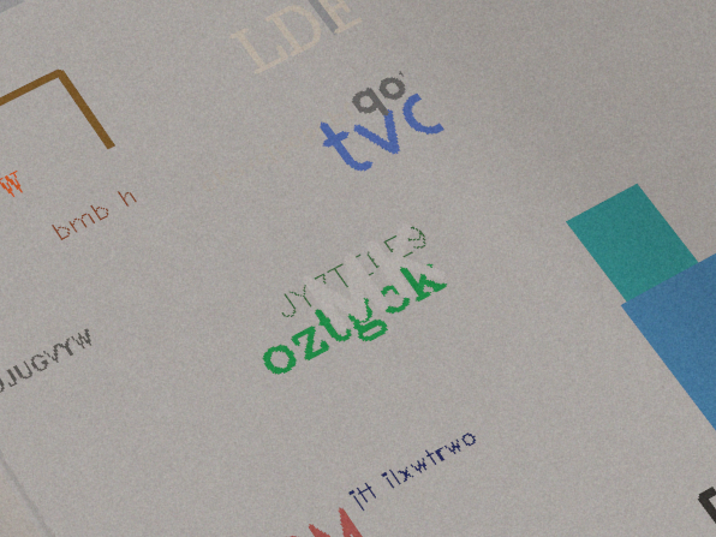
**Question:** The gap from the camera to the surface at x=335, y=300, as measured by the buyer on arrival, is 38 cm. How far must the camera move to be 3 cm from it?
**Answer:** 35 cm

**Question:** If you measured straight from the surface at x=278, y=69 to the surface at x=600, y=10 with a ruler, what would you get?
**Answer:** About 4.1 cm

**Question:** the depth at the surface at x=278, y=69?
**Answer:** About 39.6 cm

